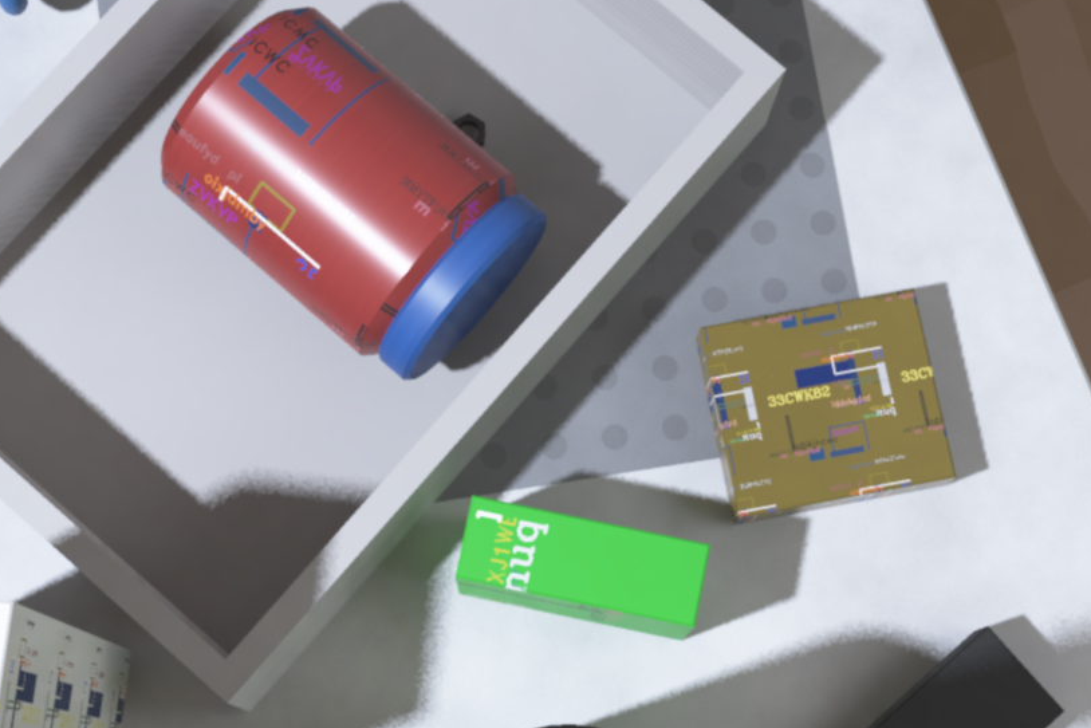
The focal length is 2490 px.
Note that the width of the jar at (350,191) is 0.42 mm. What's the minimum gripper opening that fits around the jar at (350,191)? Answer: Roughly 84 mm. The 0.42 mm figure must have the wrong number or unit.
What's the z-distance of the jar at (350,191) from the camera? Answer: 878 mm or so.
